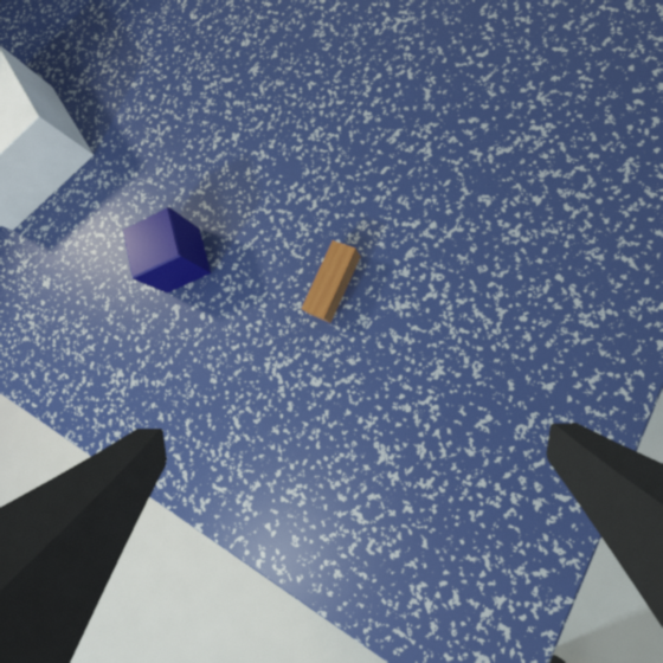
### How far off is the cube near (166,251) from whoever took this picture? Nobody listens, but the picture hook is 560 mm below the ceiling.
~374 mm

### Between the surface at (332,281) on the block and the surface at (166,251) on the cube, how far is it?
~145 mm

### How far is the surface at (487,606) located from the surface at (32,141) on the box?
~577 mm

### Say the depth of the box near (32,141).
~441 mm

